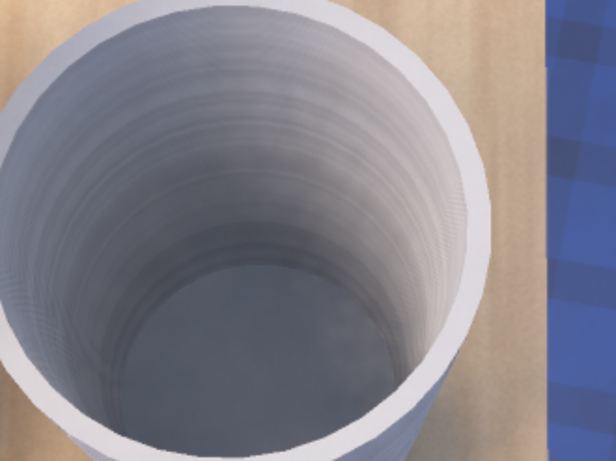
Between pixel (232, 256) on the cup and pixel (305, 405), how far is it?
A straight line from pixel (232, 256) on the cup to pixel (305, 405) would be 2.5 centimeters long.
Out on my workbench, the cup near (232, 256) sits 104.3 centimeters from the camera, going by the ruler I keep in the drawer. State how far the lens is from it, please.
The distance between the lens and the cup near (232, 256) is 104.3 centimeters.
